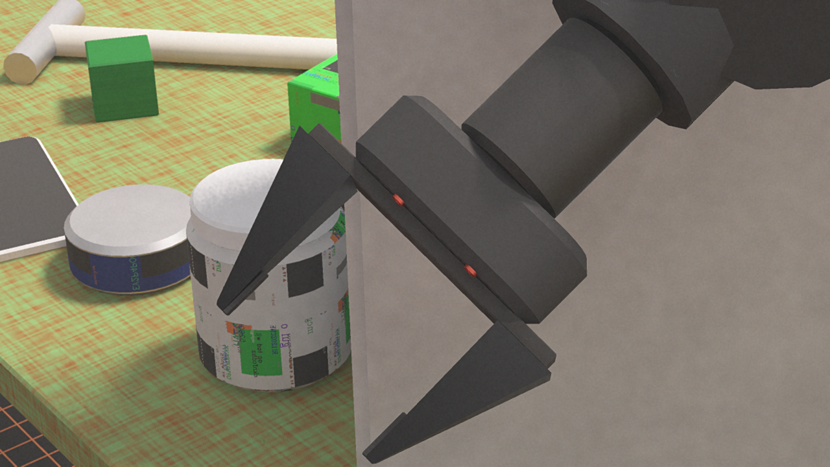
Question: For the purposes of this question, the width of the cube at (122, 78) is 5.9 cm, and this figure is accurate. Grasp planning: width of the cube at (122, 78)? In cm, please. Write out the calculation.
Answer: Actual span ≈ 5.9 cm (from the question)
No estimate is needed, so the answer is 5.9 cm.
